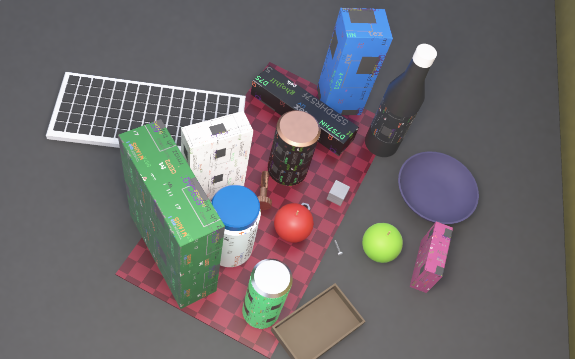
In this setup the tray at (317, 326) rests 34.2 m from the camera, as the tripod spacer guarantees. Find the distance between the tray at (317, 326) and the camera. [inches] It looks closer to 34.2 inches, so I'd double-check that 34.2 m.
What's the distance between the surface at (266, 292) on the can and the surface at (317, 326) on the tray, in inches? Roughly 6.2 inches
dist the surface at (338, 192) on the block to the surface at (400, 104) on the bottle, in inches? Roughly 6.6 inches
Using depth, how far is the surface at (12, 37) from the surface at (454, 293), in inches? Roughly 33.6 inches
